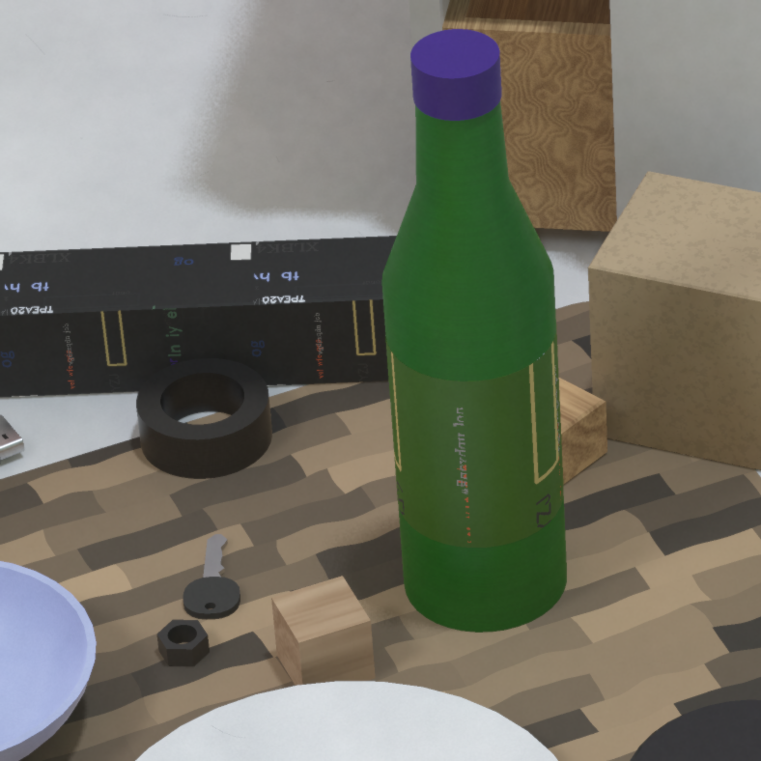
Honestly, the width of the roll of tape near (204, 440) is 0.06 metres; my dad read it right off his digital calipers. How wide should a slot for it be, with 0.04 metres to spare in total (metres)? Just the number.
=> 0.1
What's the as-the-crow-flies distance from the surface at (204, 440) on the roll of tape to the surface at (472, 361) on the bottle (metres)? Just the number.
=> 0.21
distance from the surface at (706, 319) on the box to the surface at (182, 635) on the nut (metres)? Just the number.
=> 0.27
